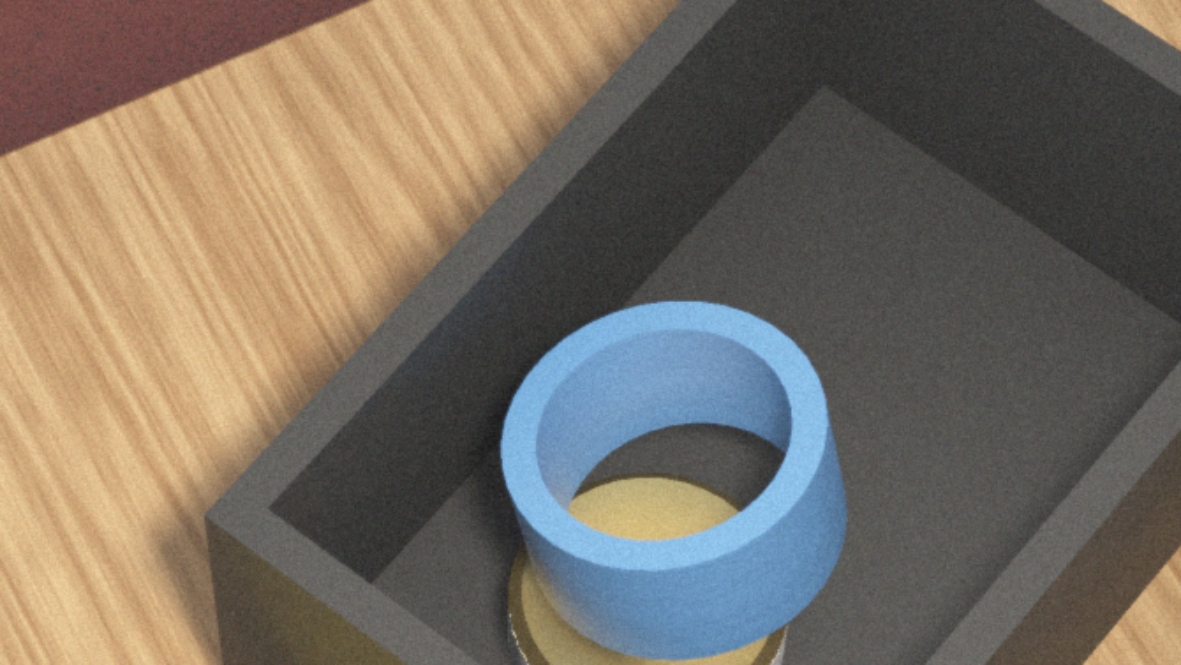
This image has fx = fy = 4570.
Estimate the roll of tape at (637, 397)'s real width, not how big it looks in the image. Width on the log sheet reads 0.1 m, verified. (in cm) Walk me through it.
Physical size = 10.0 cm (as stated)
No estimate is needed, so the answer is 10.0 cm.
